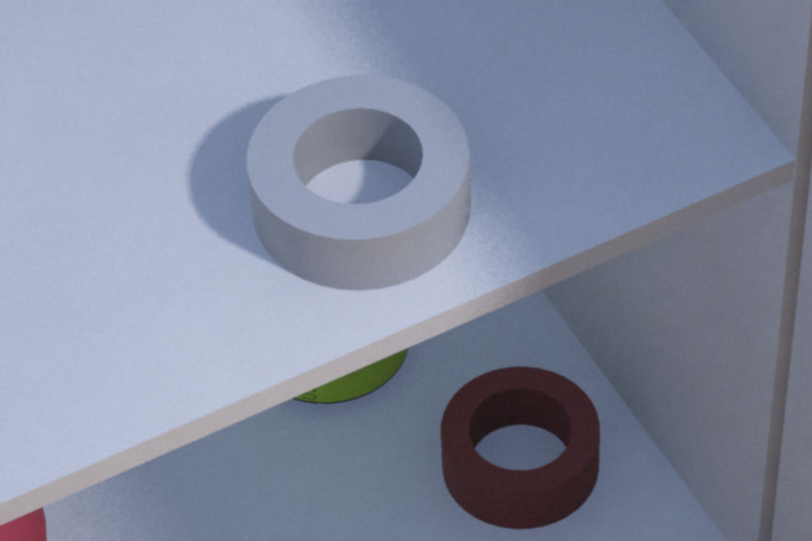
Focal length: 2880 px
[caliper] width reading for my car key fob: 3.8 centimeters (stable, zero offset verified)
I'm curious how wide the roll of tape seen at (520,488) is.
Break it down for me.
Distance ≈ 89.0 cm
Edge pixels: (441, 447), (599, 447)
Size in the image = 599 − 441 = 158 px
True size = distance × size in the image / focal length = 89.0 × 158 / 2880 = 4.9 cm
